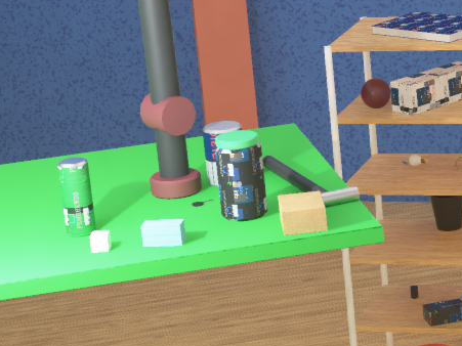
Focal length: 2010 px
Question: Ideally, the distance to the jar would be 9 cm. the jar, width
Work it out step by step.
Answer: Depth: about 351.2 cm
Edges: (218, 178), (263, 173)
Size in the image = sqrt((263 - 218)^2 + (178 - 173)^2) = 45 px
True size = depth * size in the image / focal length = 351.2 * 45 / 2010 = 7.9 cm
